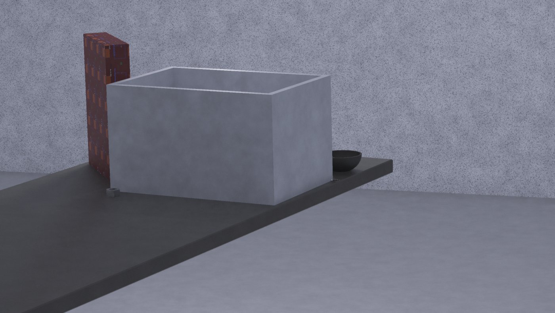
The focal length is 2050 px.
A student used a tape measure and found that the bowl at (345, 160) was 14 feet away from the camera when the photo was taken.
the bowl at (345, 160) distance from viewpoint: 14 feet
